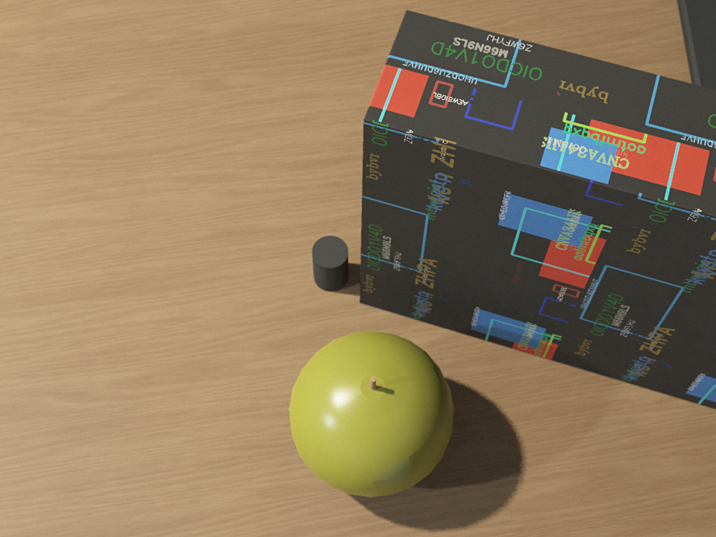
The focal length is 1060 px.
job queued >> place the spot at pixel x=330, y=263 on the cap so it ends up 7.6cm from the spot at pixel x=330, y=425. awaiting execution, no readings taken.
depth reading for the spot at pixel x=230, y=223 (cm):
58.9
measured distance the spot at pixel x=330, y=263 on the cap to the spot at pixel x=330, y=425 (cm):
10.5
